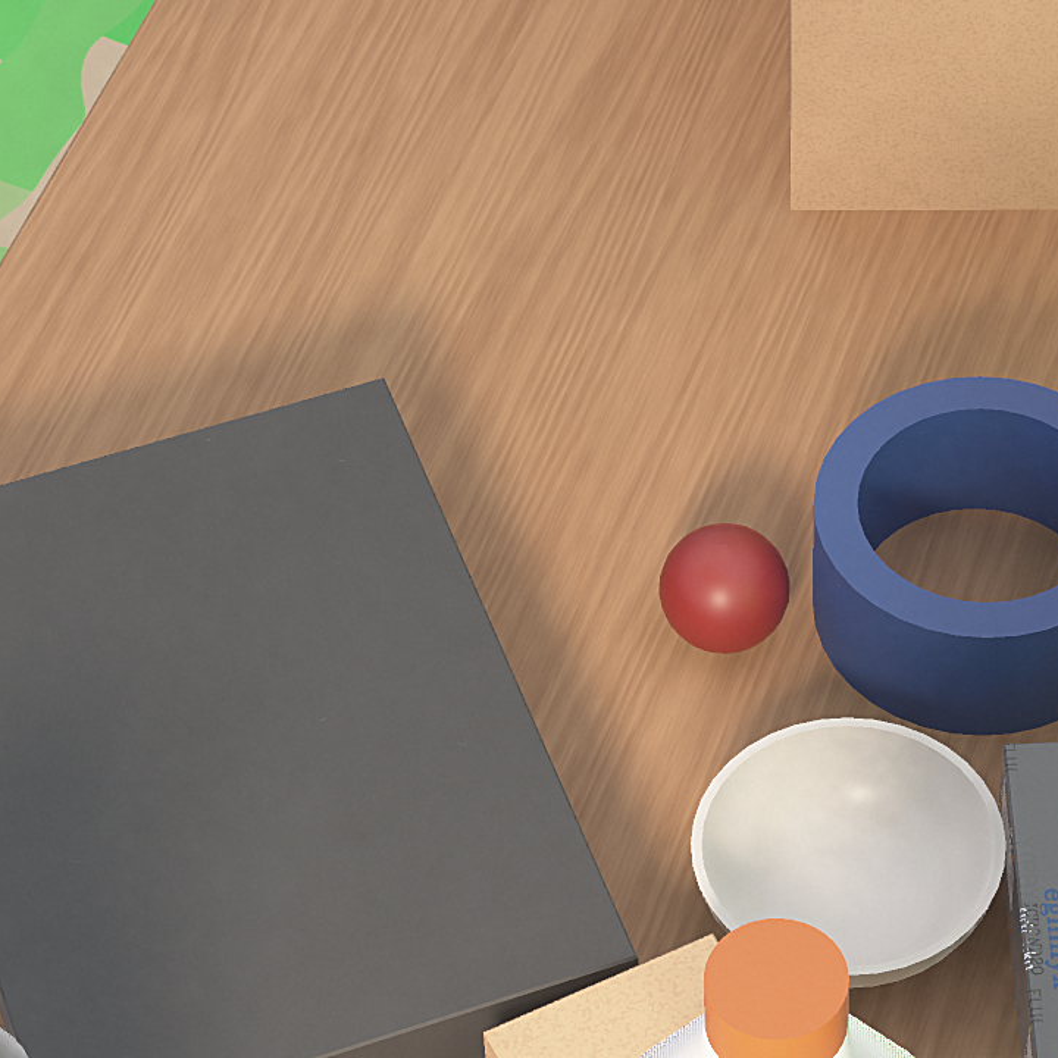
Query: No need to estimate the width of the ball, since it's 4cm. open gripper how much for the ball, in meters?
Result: 0.04 m
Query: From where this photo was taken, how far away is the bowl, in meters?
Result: 1.37 m
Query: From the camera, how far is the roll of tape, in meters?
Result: 1.44 m
